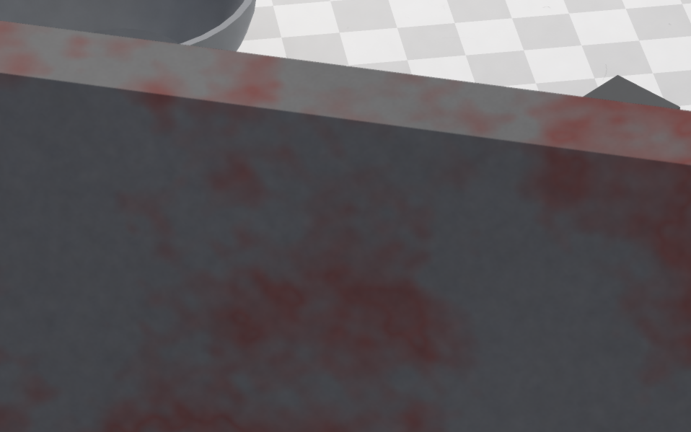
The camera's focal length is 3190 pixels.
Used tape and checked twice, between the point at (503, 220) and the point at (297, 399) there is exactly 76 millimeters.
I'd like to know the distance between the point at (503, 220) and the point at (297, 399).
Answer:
76 millimeters
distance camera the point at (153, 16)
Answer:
1329 millimeters
